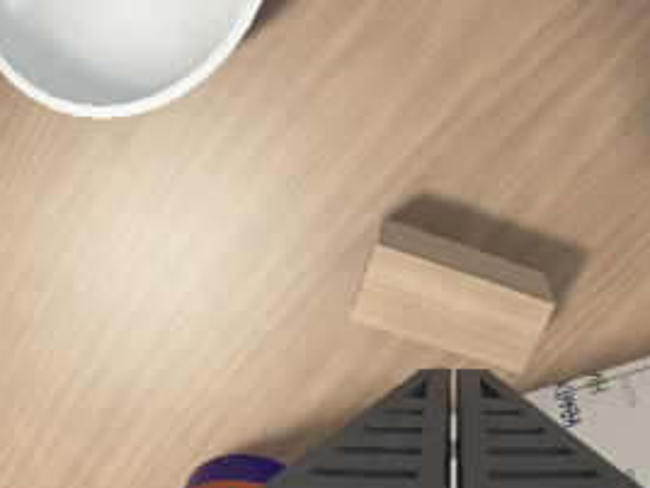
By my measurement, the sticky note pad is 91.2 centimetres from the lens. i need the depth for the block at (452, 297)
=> About 18 centimetres
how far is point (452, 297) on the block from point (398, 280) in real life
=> About 1.5 centimetres
